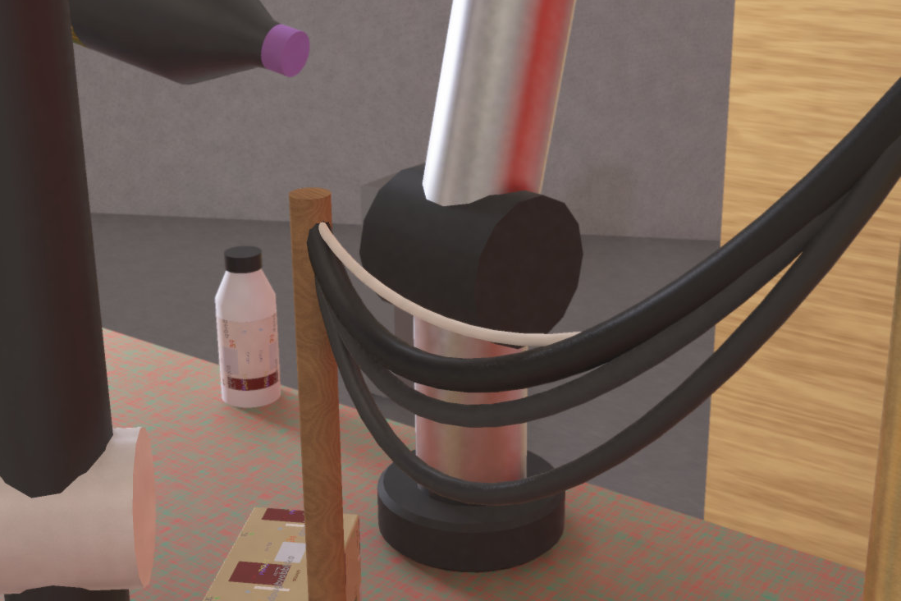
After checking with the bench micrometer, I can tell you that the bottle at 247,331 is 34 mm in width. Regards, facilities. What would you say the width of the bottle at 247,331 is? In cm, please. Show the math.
Physical size = 3.4 cm (given)
So the width is 3.4 cm.
